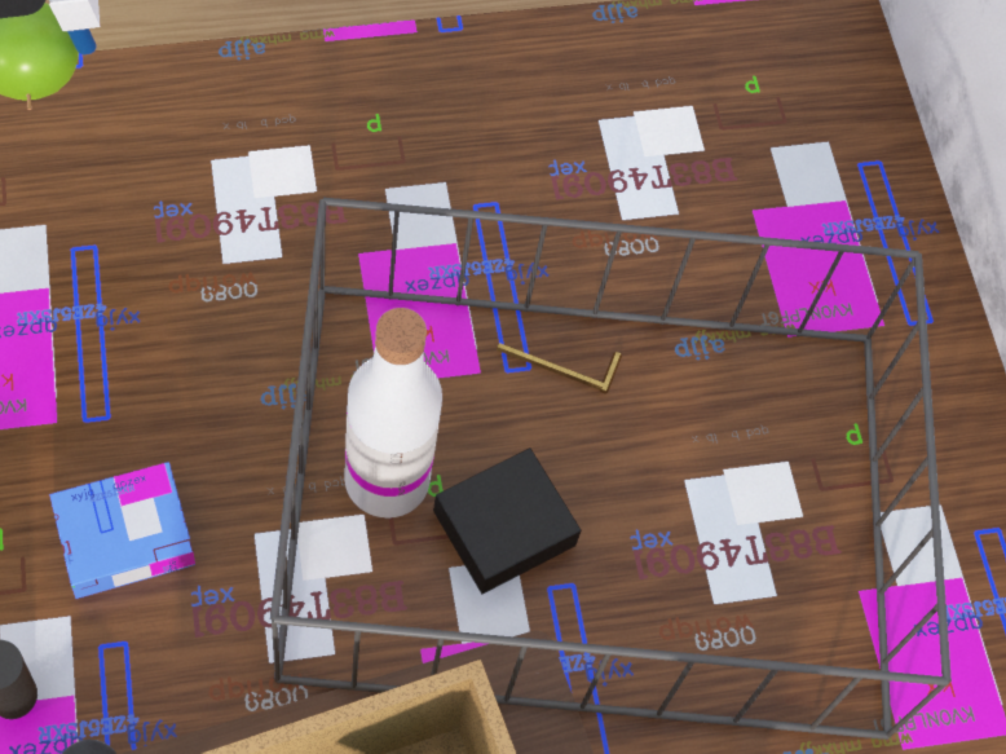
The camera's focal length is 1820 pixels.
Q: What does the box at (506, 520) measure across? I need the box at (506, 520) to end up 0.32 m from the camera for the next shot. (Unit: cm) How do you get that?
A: Depth ≈ 123.1 cm
Edge pixels: (453, 547), (558, 493)
Size in the image = √((558 - 453)² + (547 - 493)²) = 118 px
Physical size = depth × size in the image / focal length = 123.1 × 118 / 1820 = 8.0 cm
